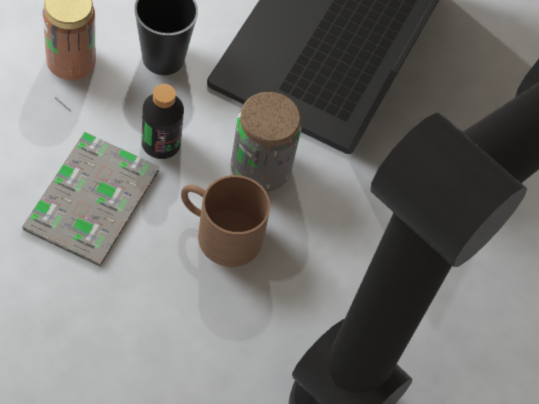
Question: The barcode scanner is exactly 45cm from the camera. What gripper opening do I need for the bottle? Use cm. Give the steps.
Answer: Distance from the camera: about 176.7 cm
Opposite edges: (142, 120), (182, 122)
Size in pixels = sqrt((182 - 142)^2 + (122 - 120)^2) = 40 px
Focal length: about 1300 px
Physical size = distance from the camera * size in pixels / focal length = 176.7 * 40 / 1300 = 5.4 cm
